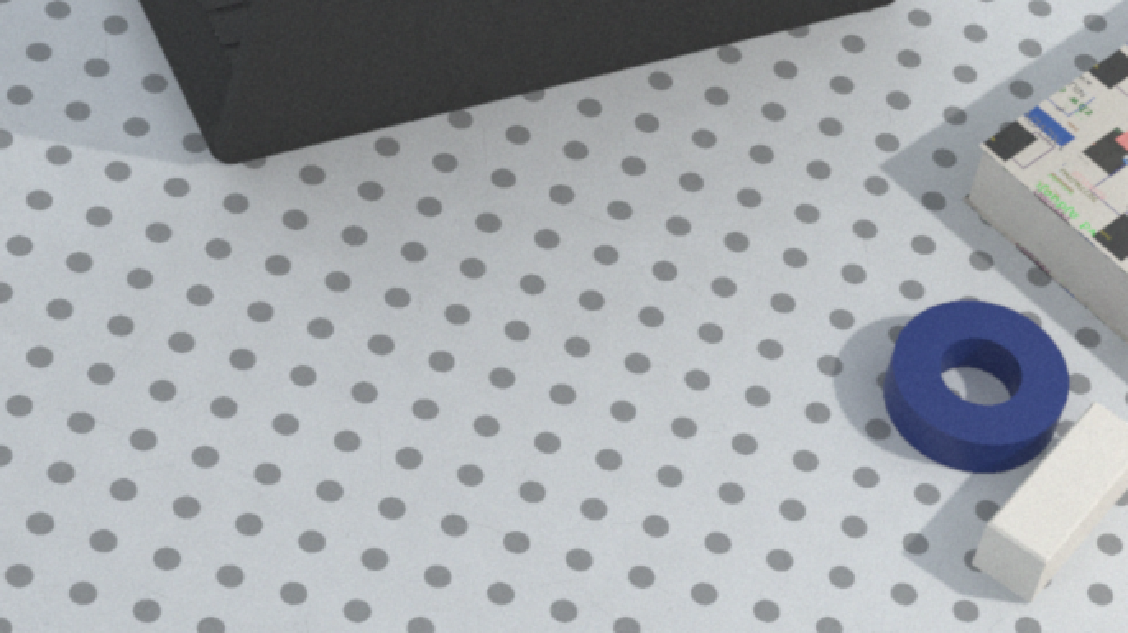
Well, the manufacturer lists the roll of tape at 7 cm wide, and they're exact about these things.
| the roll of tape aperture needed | 7 cm. |
